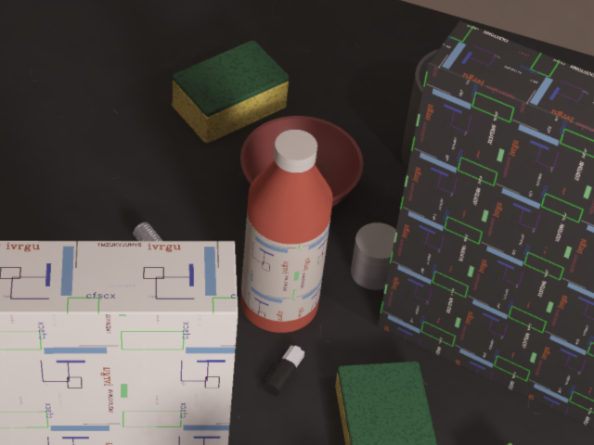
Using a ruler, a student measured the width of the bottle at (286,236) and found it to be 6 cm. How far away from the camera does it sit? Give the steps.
Physical size ≈ 6.0 cm, as given
Endpoints: (246, 226), (326, 236)
Apparent size = √((326 − 246)² + (236 − 226)²) = 81 px
Focal length ≈ 1550 px
Distance = focal length × physical size ÷ apparent size = 1550 × 6.0 ÷ 81 = 114.8 cm
